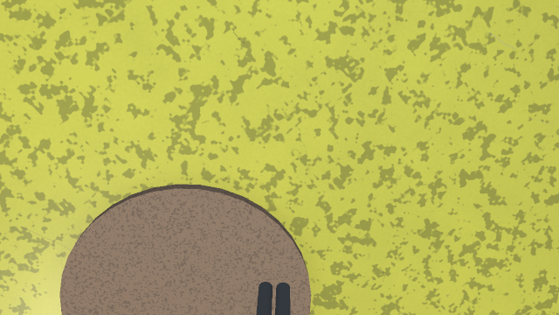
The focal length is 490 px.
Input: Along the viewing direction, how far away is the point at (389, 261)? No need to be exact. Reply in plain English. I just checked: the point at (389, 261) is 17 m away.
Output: Roughly 17 centimeters. The 17 m figure must have the wrong number or unit.
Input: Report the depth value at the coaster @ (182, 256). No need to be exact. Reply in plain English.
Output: About 16 centimeters.
